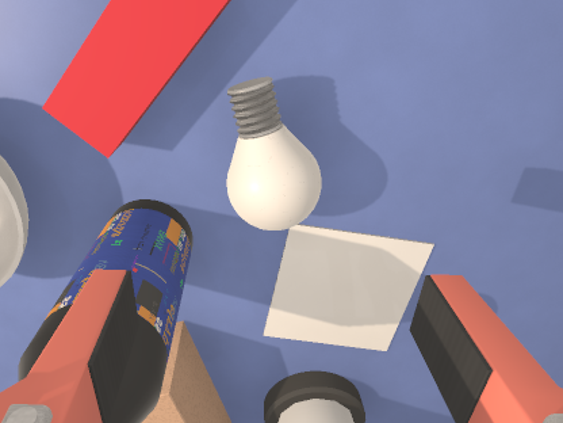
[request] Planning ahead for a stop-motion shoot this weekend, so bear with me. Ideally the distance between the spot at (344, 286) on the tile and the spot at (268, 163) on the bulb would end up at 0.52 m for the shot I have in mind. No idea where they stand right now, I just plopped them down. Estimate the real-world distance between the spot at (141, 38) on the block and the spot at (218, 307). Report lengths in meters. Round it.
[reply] 0.2 m
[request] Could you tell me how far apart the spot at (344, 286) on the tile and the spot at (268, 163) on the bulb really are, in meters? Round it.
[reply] 0.14 m
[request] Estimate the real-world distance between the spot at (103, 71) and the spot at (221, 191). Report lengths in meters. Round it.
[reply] 0.1 m
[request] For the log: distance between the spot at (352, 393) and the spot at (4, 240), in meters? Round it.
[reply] 0.3 m
